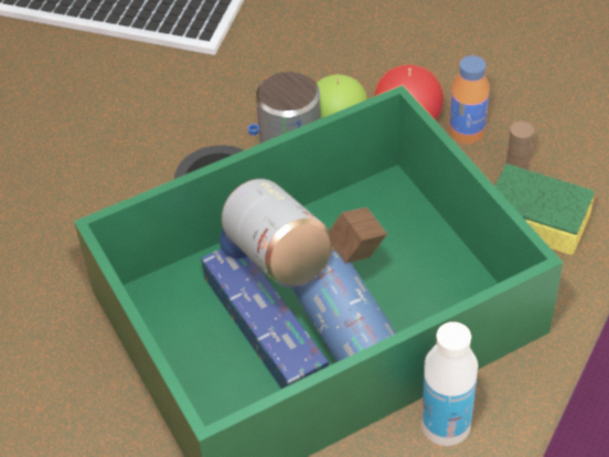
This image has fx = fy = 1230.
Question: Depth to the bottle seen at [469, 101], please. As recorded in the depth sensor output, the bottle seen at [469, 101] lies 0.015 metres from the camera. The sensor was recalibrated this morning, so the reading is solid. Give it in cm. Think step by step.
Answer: 0.015 metres can't be right, so I'll go by the picture.
True size ≈ 4.3 cm
Endpoints: (451, 97), (487, 101)
Size in the image = sqrt((487 - 451)^2 + (101 - 97)^2) = 36 px
Distance from the camera = focal length * true size / size in the image = 1230 * 4.3 / 36 = 146.9 cm
